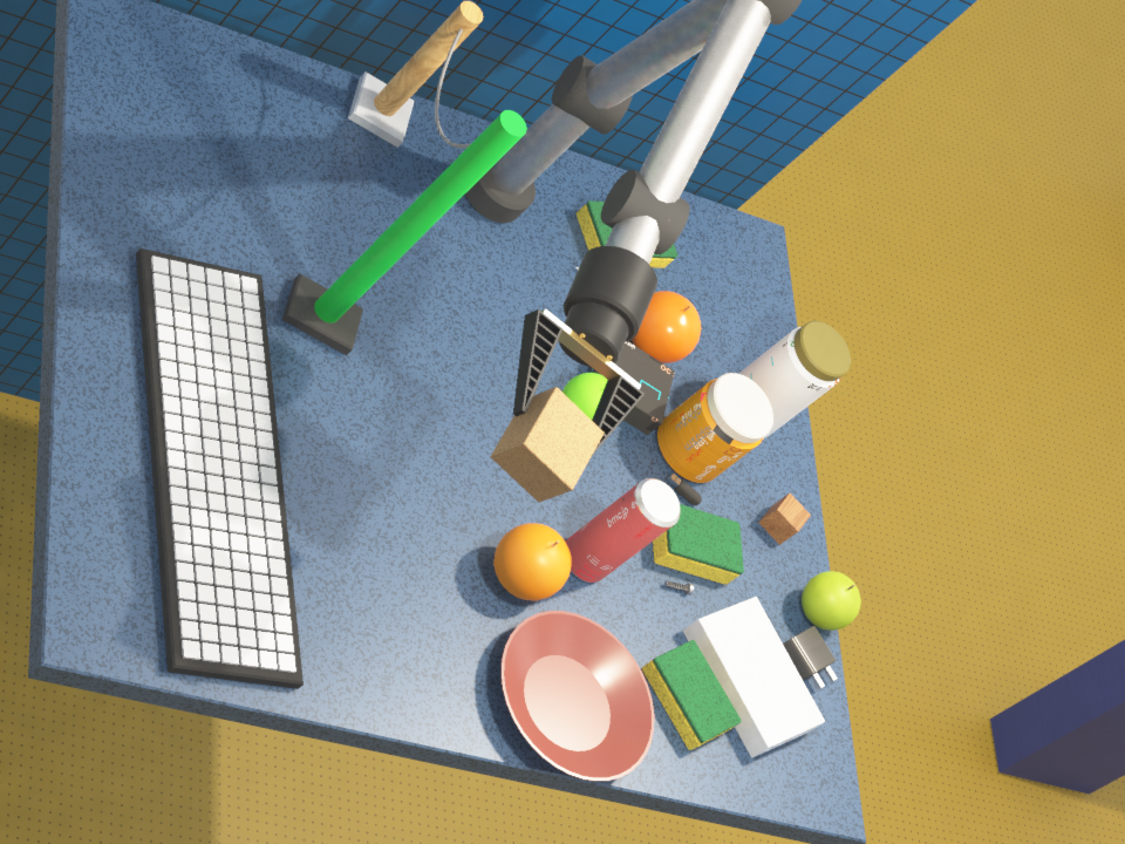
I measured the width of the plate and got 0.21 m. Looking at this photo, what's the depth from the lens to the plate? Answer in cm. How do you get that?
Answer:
Actual span = 21.0 cm (from the question)
Edges: (513, 631), (641, 759)
Apparent span = √((641 − 513)² + (759 − 631)²) = 181 px
Focal length ≈ 2700 px
Distance = focal length × actual span / apparent span = 2700 × 21.0 / 181 = 313.3 cm
